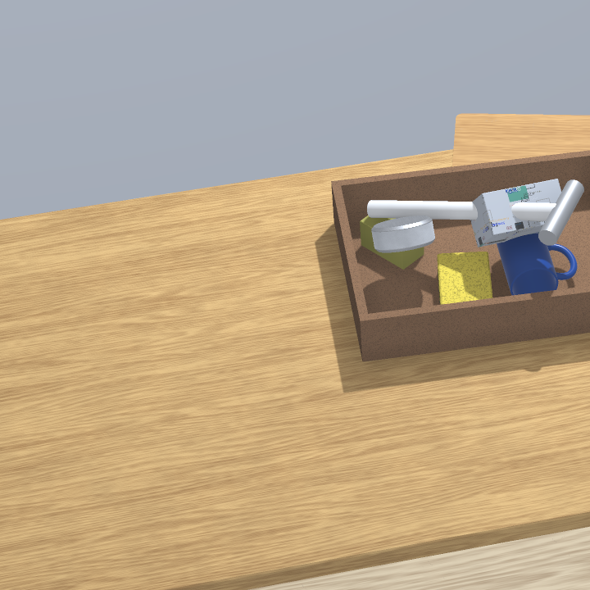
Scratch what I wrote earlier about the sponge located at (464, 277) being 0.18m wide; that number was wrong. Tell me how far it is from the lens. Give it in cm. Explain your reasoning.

Physical span ≈ 7.1 cm
Edges: (438, 279), (490, 275)
Span in the image = √((490 − 438)² + (279 − 275)²) = 52 px
Focal length ≈ 2140 px
Distance = focal length × physical span ÷ span in the image = 2140 × 7.1 ÷ 52 = 292.2 cm
